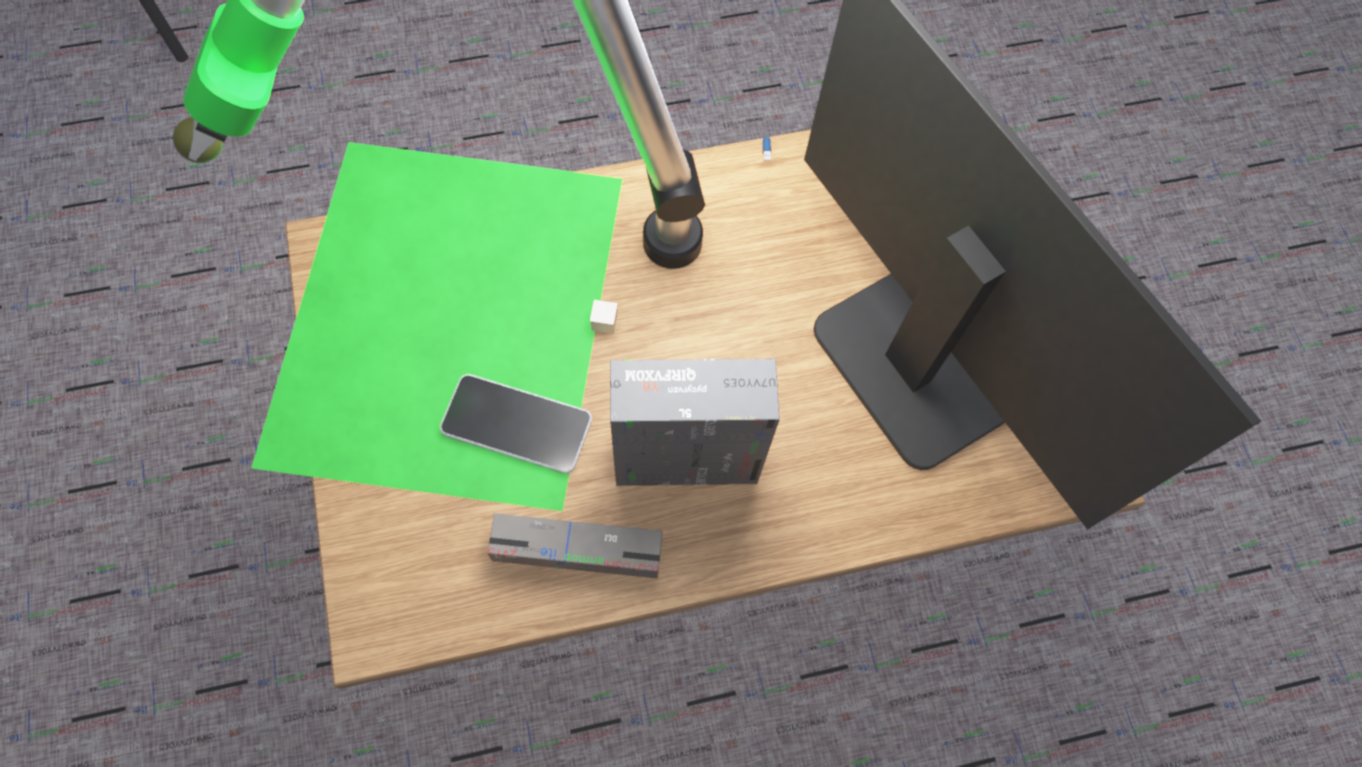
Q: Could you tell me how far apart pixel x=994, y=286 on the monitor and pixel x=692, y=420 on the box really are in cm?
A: Around 30.8cm.
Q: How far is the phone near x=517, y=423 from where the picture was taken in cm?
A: Around 117.1cm.
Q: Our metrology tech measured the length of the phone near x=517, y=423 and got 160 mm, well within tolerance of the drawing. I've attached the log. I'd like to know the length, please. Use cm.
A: 16cm.
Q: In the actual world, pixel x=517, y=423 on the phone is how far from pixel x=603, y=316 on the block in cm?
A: Around 15.9cm.
